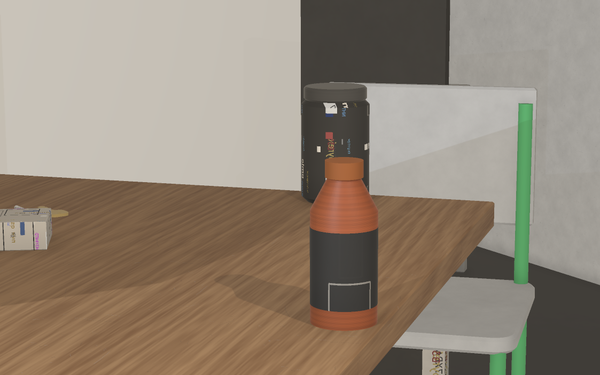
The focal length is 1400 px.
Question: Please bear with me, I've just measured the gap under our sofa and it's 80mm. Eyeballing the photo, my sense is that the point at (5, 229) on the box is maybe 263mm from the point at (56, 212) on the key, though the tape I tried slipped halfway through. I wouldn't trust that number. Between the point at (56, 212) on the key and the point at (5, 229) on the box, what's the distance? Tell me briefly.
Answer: Straight line: 167mm.

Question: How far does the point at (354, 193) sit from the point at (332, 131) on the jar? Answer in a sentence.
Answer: I'd say 471mm.

